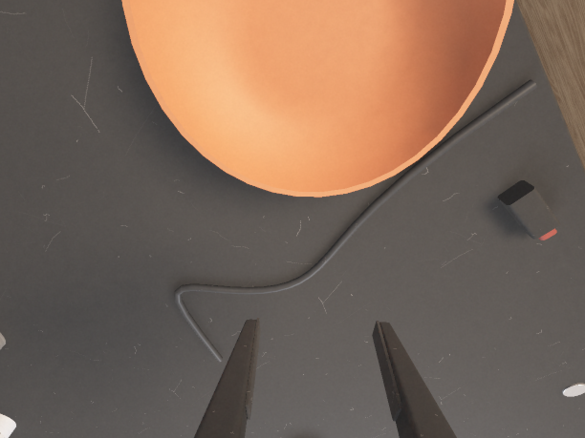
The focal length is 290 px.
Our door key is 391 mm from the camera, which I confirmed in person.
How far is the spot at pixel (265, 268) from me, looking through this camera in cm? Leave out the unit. 23.1
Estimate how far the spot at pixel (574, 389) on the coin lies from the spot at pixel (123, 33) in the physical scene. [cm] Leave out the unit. 51.5
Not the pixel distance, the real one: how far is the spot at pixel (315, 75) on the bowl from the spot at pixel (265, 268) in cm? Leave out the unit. 14.3
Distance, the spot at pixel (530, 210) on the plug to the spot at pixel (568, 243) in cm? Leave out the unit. 6.6
